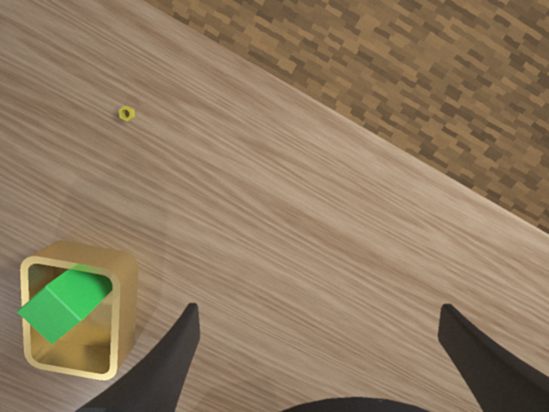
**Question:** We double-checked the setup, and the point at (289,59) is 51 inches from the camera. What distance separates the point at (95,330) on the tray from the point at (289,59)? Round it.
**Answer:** Roughly 46 inches.

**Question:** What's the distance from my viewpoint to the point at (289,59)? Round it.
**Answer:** 51 inches.

